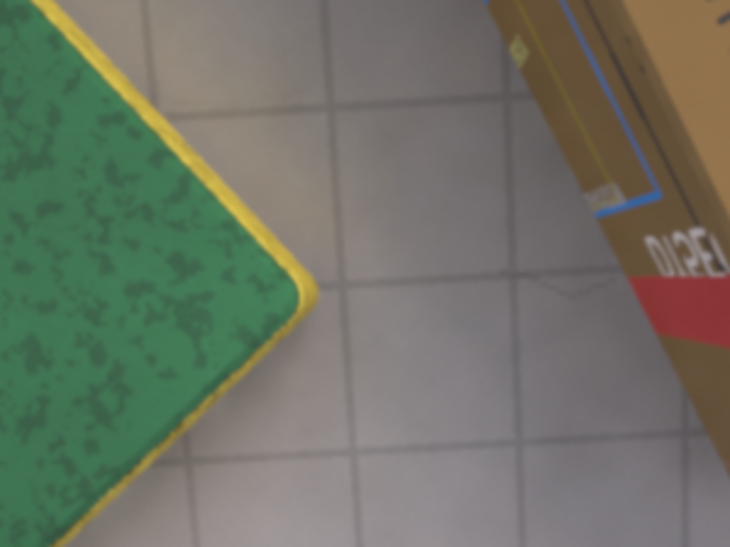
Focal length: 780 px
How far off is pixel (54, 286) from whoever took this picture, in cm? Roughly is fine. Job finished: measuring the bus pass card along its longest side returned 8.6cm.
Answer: Approximately 9cm.
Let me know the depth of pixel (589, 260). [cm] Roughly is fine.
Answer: It's roughly 12cm from the lens.
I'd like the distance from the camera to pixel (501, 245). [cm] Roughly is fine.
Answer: Roughly 12cm.
